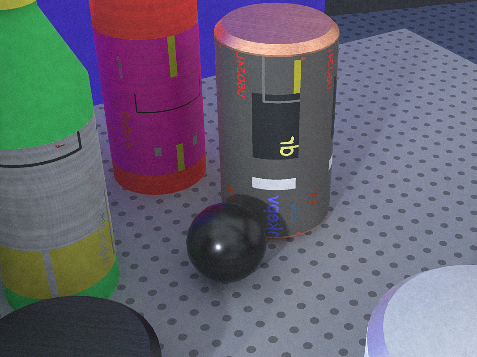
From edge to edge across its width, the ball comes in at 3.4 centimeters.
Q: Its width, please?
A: 3.4 centimeters
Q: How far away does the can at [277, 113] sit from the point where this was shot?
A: 29.9 centimeters
